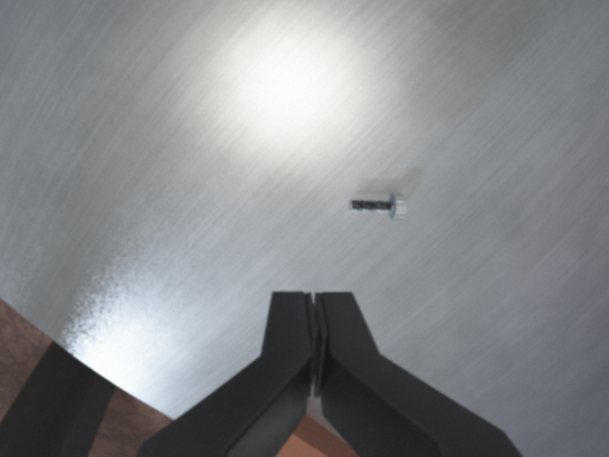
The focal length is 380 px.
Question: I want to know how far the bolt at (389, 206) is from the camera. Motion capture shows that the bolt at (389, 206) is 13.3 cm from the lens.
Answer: 13.3 cm

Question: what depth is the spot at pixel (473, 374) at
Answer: 18.3 cm

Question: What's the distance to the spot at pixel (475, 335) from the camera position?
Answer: 17.1 cm

